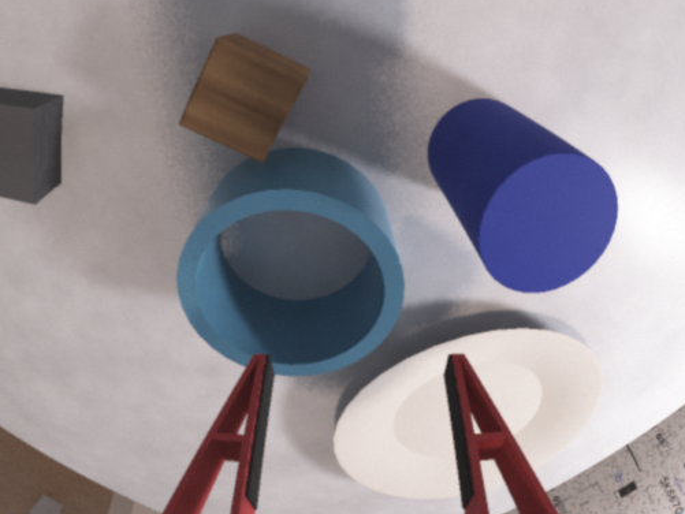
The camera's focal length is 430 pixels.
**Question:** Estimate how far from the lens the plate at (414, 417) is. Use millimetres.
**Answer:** around 284 millimetres

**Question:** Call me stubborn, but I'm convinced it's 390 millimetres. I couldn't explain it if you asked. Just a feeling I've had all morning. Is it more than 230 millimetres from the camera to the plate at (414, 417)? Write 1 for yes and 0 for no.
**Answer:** 1

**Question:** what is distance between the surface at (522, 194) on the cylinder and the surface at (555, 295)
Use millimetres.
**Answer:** around 145 millimetres

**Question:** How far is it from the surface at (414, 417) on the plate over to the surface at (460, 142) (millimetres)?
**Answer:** around 202 millimetres

